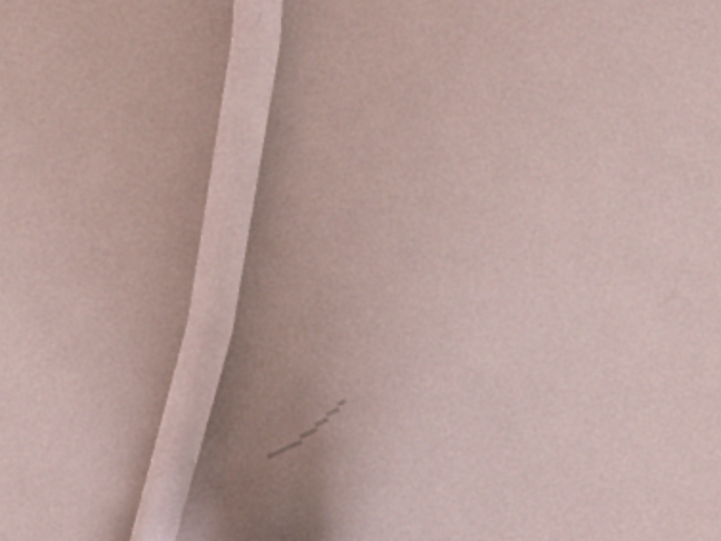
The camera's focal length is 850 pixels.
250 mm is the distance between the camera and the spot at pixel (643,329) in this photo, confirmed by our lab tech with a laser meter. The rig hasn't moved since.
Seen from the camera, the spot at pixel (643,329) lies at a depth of 250 mm.
